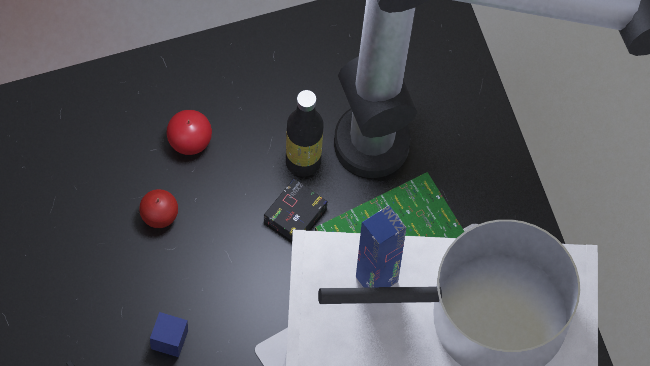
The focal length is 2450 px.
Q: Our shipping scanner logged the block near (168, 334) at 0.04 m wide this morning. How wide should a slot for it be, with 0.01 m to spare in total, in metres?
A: Going by the figure you gave, it's 0.05 m.
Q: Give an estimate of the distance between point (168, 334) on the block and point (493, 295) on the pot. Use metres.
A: I get 0.5 m.
